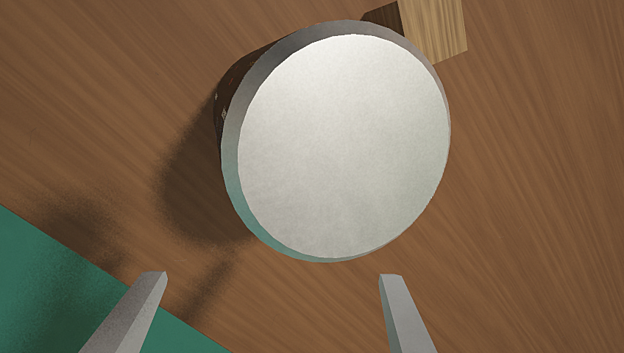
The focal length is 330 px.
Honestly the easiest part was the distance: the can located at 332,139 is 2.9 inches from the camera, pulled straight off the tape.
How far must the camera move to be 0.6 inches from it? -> 2.3 inches
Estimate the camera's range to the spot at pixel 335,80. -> 2.8 inches
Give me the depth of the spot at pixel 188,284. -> 6.7 inches
